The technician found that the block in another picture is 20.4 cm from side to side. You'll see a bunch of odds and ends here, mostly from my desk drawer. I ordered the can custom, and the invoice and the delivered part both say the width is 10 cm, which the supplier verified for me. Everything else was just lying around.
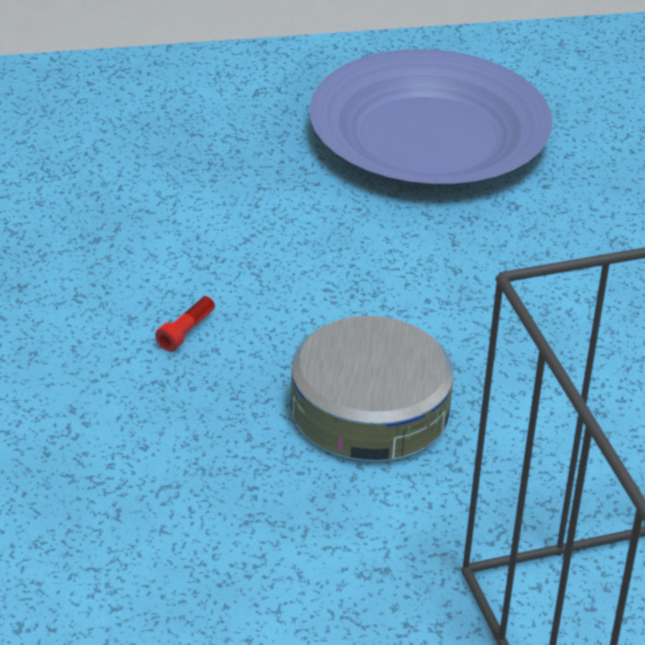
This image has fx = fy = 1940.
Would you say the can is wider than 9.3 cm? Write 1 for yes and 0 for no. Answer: 1
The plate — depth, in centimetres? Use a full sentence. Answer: Relative to the camera, the plate sits at a depth of 151.4 cm.
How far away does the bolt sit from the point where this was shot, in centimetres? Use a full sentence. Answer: The bolt sits 129.7 cm from the camera.
